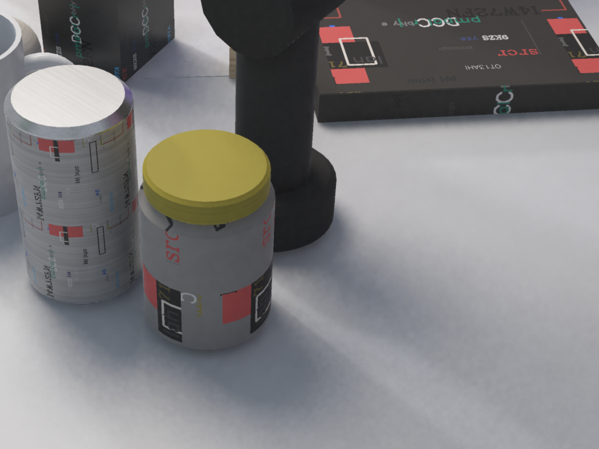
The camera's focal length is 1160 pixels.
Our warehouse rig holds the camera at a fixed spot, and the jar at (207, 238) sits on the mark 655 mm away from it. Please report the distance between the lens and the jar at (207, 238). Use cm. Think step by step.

Distance ≈ 65.5 cm, as given
Answer: 65.5 cm
